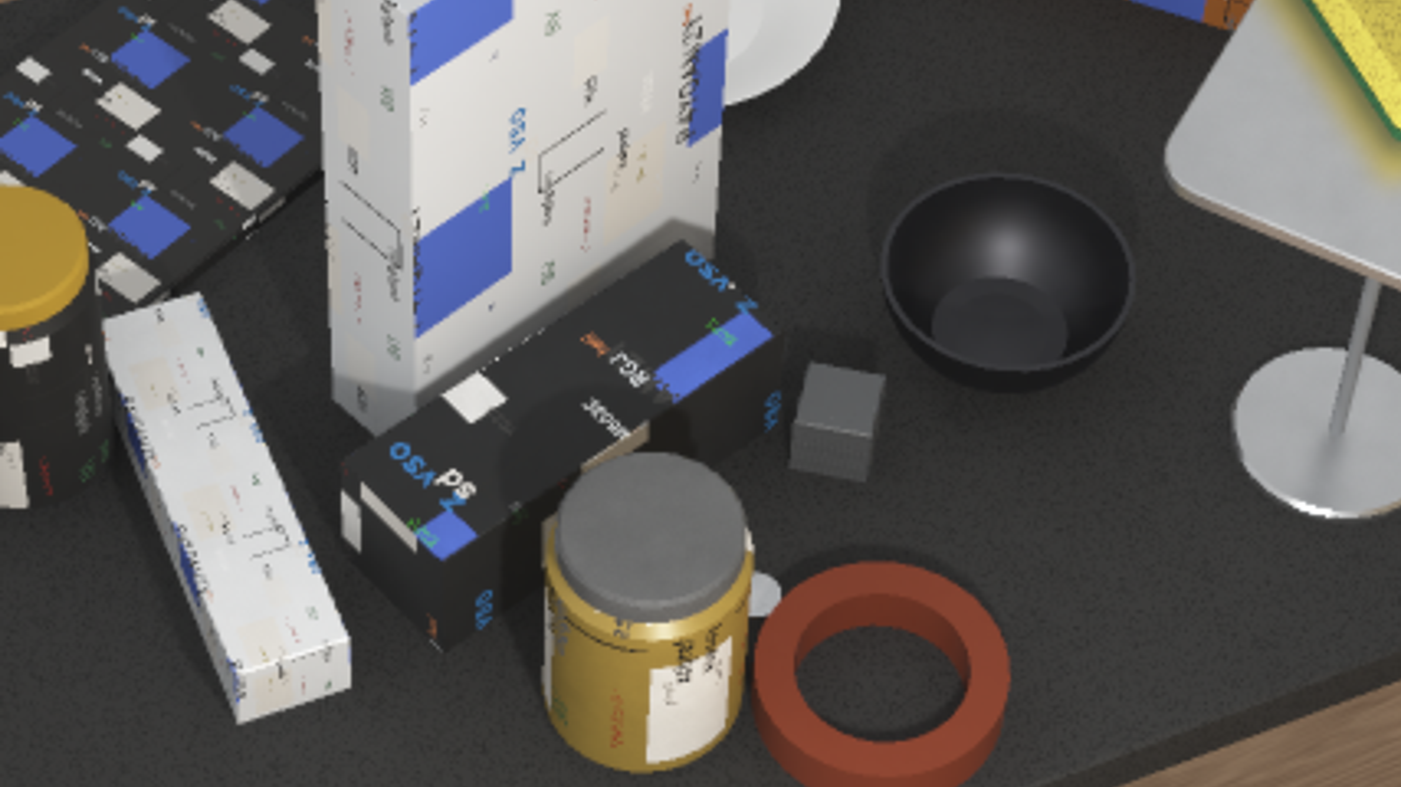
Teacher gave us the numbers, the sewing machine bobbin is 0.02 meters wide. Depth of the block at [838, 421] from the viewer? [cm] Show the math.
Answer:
Physical size ~ 3.6 cm
Opposite edges: (795, 414), (876, 429)
Apparent size = sqrt((876 - 795)**2 + (429 - 414)**2) = 82 px
Focal length ~ 4160 px
Distance = focal length * physical size / apparent size = 4160 * 3.6 / 82 = 182.6 cm
